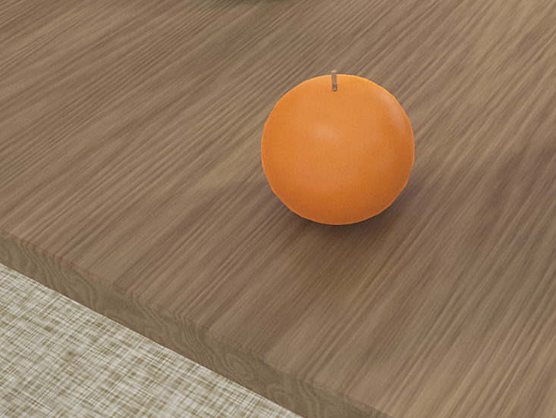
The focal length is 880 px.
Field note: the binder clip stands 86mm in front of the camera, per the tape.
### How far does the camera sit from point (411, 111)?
510mm

